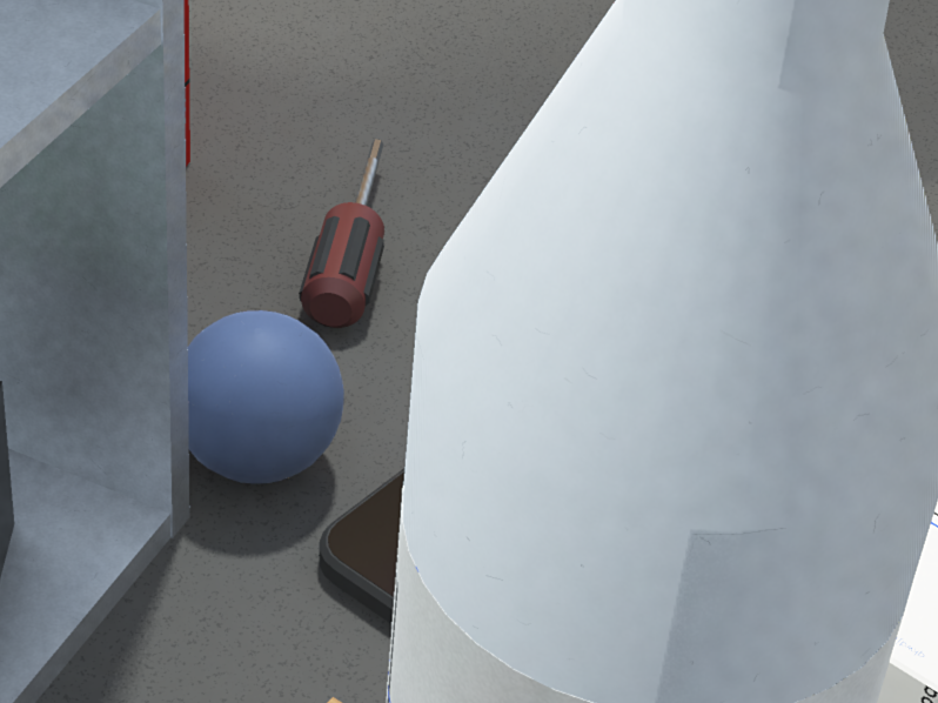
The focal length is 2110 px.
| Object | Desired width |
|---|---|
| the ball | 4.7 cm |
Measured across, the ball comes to 3.8 cm.
